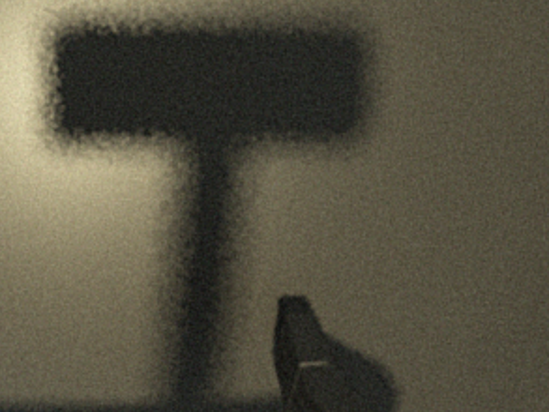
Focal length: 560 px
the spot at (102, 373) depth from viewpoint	14 cm
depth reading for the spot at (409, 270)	15 cm
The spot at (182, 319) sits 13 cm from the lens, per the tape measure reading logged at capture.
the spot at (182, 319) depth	13 cm
